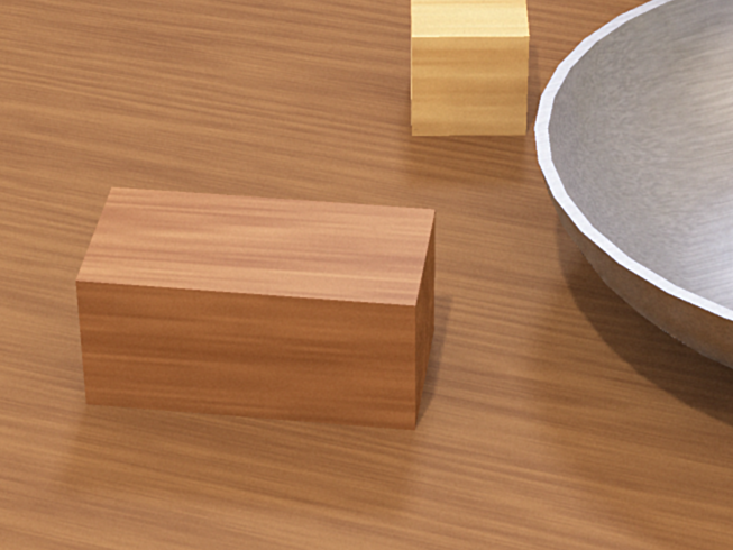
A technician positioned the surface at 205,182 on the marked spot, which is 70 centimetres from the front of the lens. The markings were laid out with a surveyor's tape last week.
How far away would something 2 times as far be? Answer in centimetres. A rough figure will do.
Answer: That would be 140 centimetres.
